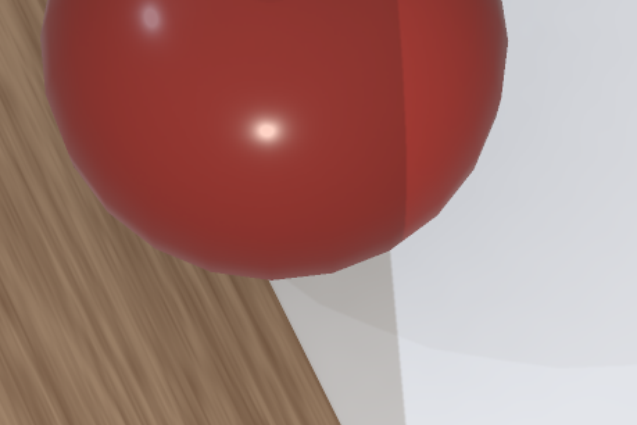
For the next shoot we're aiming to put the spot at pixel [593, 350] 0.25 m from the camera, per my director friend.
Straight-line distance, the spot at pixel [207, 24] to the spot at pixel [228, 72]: 0.007 m.
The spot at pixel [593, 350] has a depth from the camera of 0.332 m.
